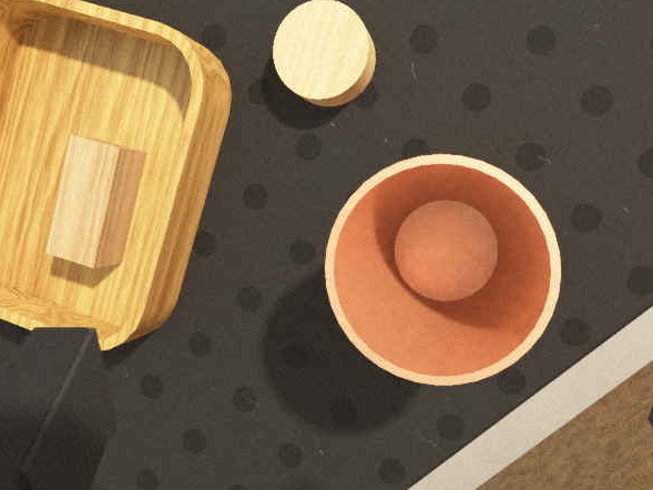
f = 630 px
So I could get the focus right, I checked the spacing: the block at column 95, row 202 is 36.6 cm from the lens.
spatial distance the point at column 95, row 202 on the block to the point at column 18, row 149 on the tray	8.9 cm
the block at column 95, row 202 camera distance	36.6 cm
